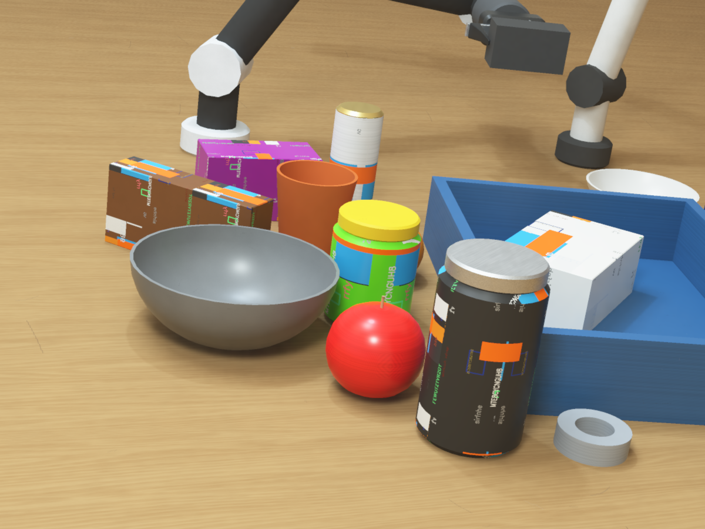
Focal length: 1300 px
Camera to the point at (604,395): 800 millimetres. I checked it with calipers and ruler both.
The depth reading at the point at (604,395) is 800 millimetres.
